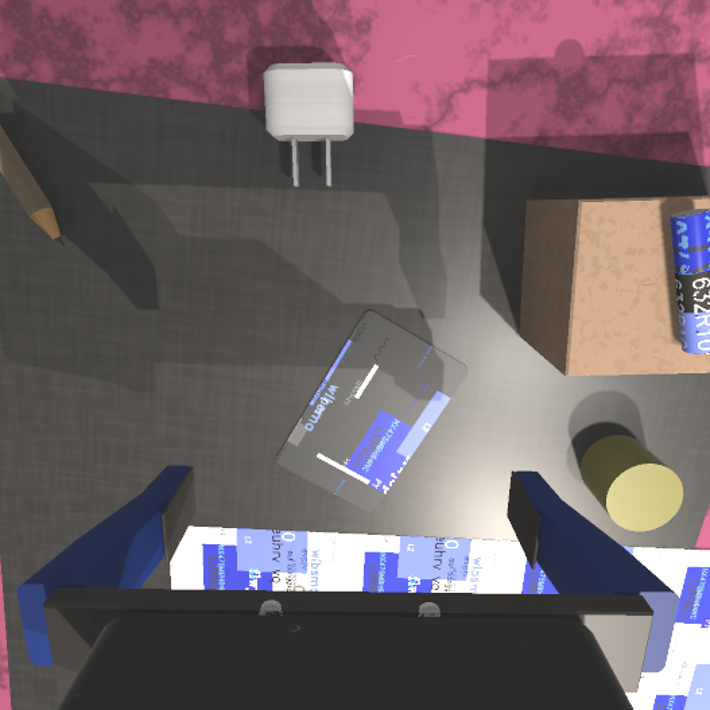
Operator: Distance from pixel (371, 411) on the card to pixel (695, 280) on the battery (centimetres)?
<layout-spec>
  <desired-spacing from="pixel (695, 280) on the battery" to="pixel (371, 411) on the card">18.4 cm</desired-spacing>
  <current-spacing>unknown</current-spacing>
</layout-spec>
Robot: About 13.7 cm
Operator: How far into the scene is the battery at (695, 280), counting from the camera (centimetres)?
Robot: About 16 cm
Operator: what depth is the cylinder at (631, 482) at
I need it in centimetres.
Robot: About 22.3 cm
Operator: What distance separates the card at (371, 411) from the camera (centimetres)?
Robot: About 24.5 cm
